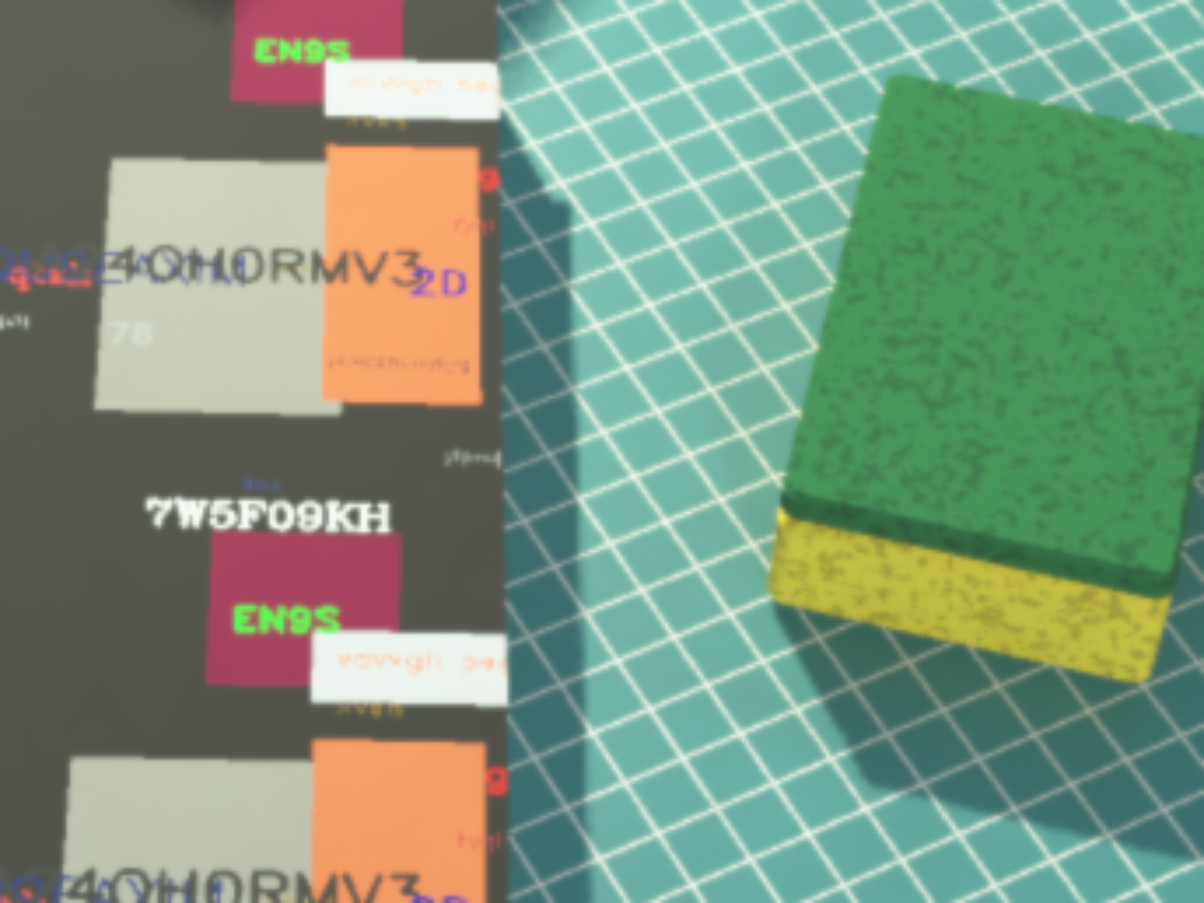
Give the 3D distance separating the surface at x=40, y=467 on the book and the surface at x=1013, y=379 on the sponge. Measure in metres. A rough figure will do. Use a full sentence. The surface at x=40, y=467 on the book and the surface at x=1013, y=379 on the sponge are 0.14 meters apart.
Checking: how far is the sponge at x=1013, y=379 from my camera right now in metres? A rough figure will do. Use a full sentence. The distance between the lens and the sponge at x=1013, y=379 is 0.63 meters.
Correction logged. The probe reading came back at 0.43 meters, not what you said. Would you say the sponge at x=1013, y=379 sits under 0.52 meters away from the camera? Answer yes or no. yes
